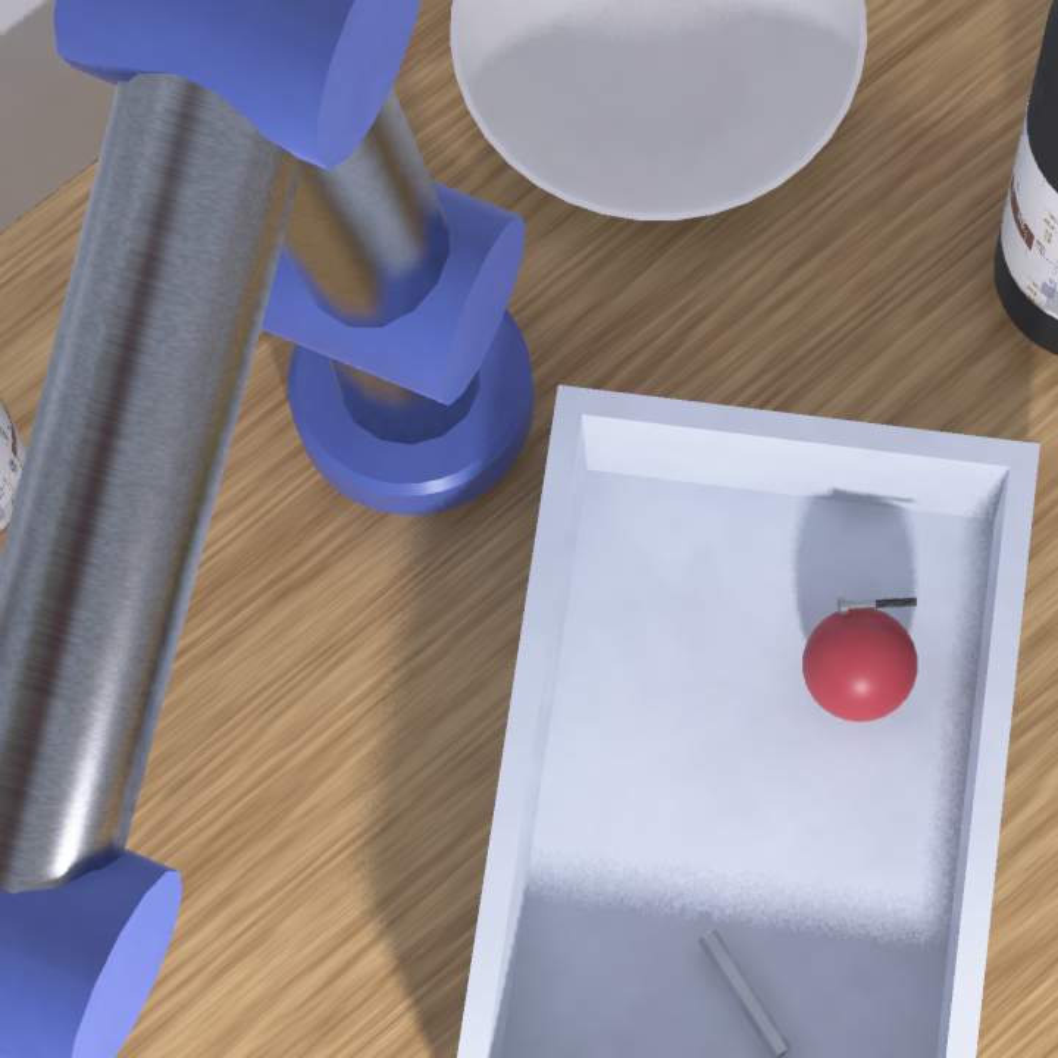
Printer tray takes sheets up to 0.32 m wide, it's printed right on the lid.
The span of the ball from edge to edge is 0.05 m.
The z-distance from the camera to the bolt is 1.4 m.
